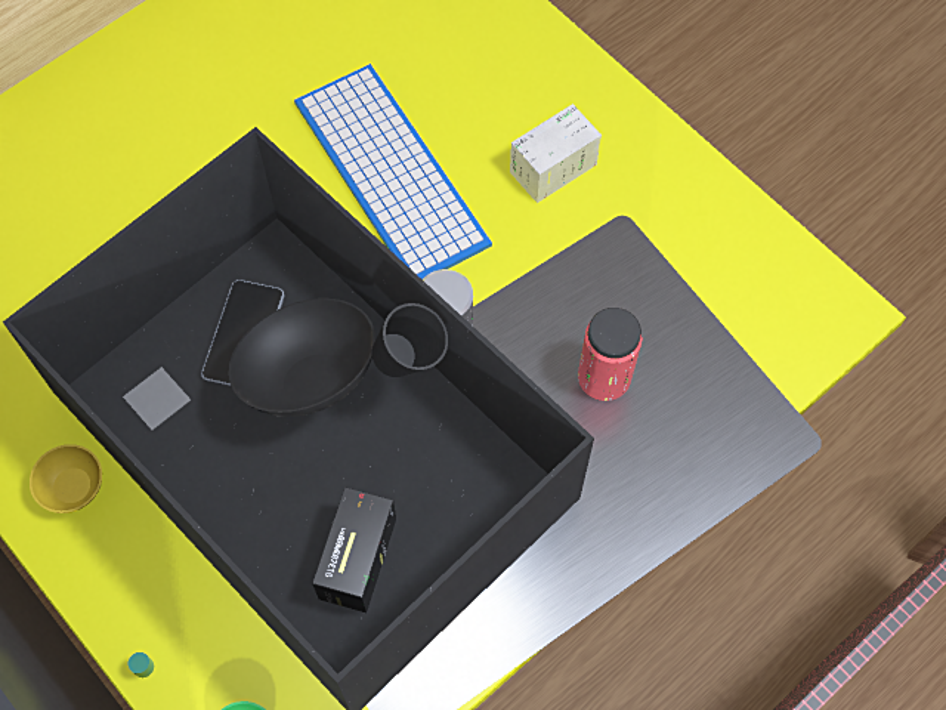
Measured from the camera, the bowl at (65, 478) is 5.8 ft away.
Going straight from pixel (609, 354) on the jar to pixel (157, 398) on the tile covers 2 ft.
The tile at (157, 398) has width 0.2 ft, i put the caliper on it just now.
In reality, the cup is 0.3 ft wide.
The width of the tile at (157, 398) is 0.2 ft.
